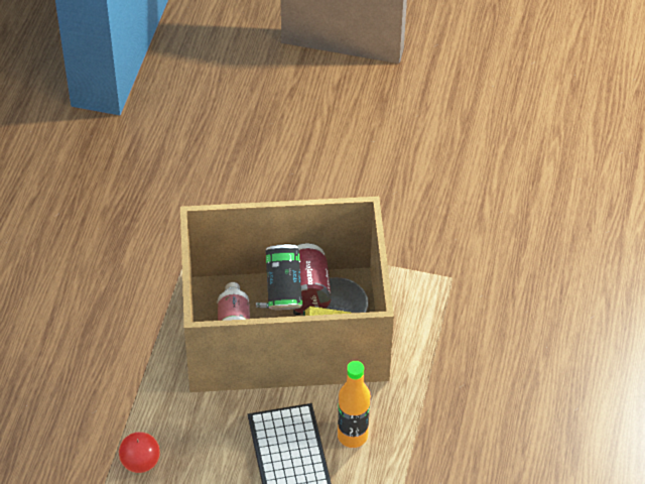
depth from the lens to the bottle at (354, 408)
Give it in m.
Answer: 3.35m.
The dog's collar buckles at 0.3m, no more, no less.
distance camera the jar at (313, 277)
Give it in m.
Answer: 3.54m.
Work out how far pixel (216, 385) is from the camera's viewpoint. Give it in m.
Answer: 3.52m.
